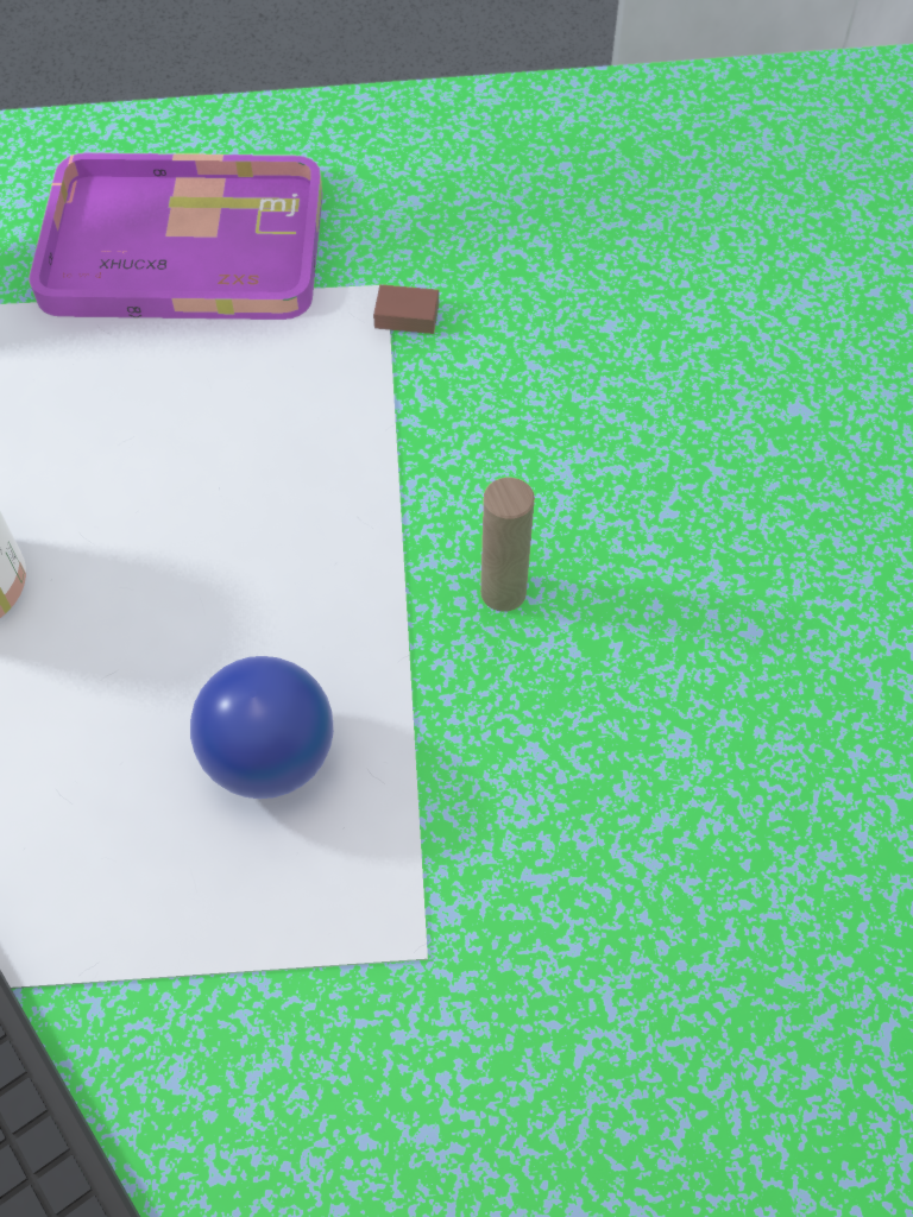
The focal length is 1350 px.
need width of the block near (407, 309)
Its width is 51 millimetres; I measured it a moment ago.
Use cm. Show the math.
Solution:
Actual size ≈ 5.1 cm, as given
So the width is 5.1 cm.
